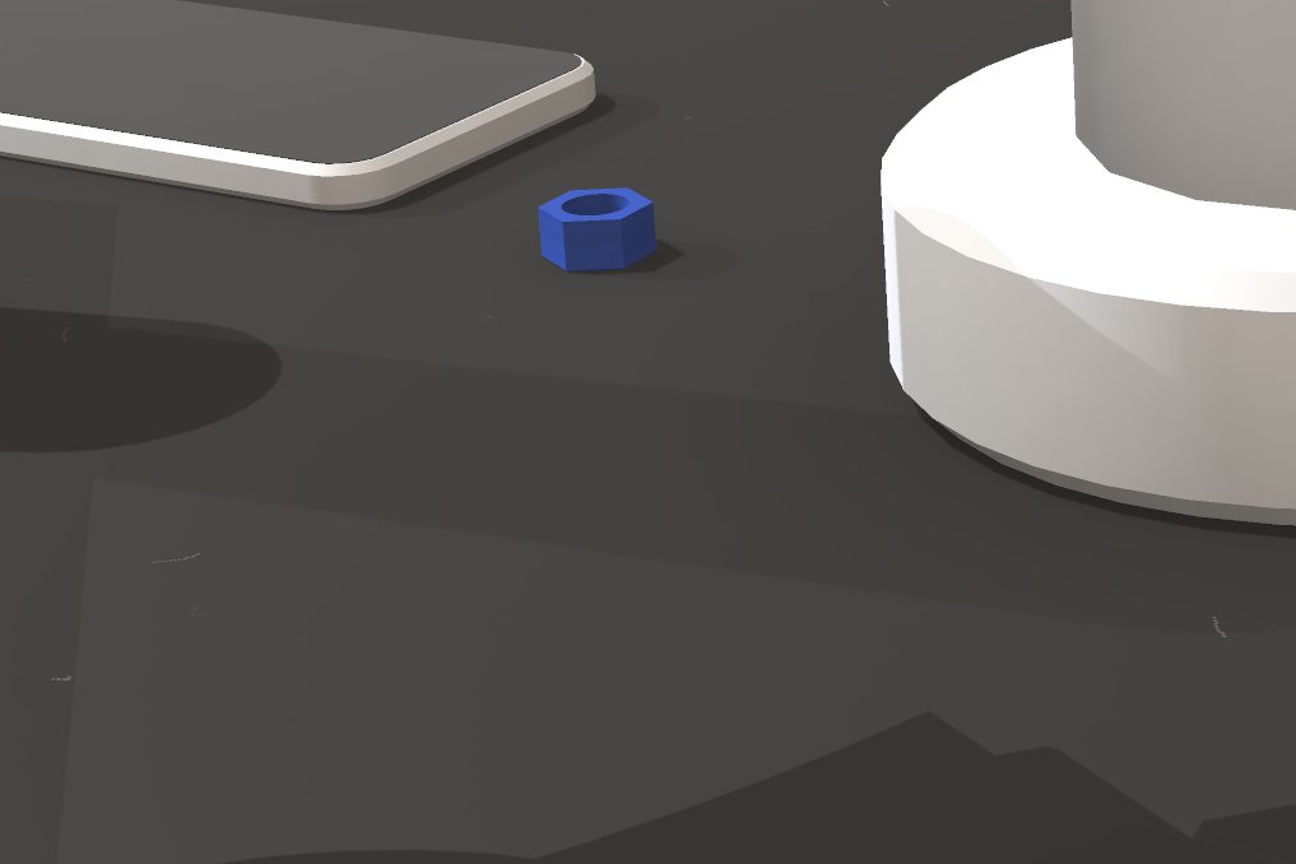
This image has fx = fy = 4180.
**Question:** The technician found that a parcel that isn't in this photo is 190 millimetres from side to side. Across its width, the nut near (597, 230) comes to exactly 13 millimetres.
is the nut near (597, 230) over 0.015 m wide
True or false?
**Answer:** false

